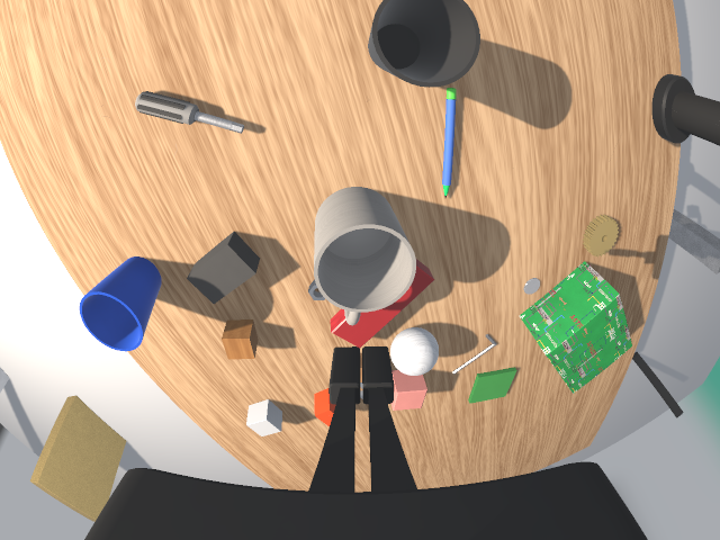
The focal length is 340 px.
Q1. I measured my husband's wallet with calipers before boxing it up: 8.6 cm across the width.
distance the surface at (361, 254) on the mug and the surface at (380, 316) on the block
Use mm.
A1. 70 mm.

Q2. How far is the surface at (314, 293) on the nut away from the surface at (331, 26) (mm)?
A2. 257 mm.

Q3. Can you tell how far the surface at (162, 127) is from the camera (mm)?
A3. 252 mm.

